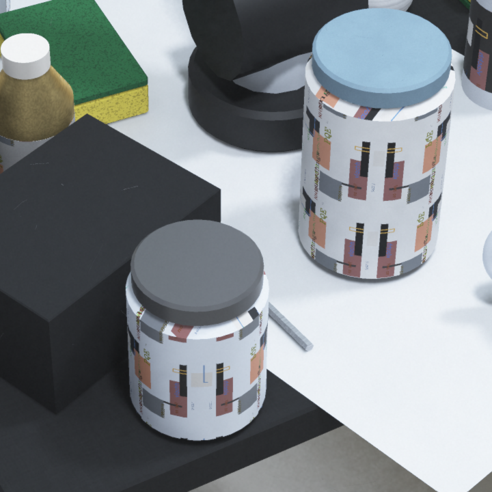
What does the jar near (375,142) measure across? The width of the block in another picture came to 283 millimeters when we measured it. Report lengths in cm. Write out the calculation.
Depth: about 116.3 cm
Edges: (302, 140), (447, 146)
Apparent size = sqrt((447 - 302)^2 + (146 - 140)^2) = 145 px
Focal length: about 1910 px
Physical size = depth * apparent size / focal length = 116.3 * 145 / 1910 = 8.8 cm
